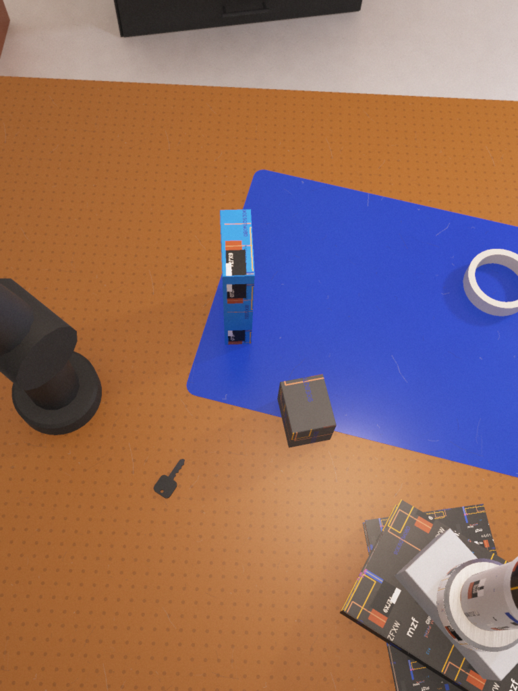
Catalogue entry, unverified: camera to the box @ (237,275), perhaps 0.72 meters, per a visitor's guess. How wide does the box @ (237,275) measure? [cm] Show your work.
Distance ~ 74.7 cm
Opposite edges: (222, 277), (254, 276)
Apparent size = sqrt((254 - 222)**2 + (277 - 276)**2) = 32 px
Focal length ~ 680 px
Physical size = distance * apparent size / focal length = 74.7 * 32 / 680 = 3.5 cm
